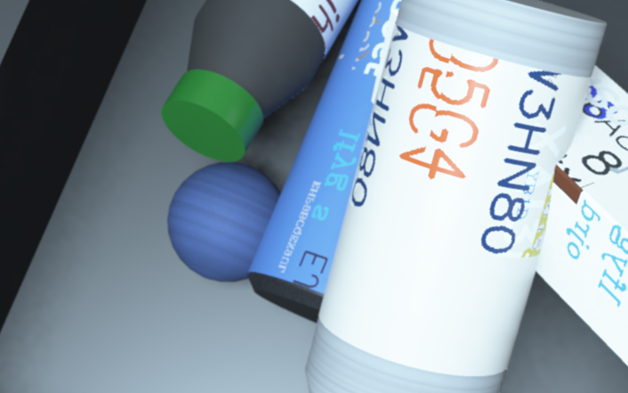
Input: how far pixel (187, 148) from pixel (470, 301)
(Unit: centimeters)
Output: 19.1
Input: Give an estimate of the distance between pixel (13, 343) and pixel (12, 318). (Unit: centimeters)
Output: 0.9
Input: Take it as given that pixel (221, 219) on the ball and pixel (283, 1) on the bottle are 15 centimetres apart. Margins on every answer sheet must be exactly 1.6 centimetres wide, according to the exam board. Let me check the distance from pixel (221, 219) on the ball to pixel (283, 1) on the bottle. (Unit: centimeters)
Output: 15
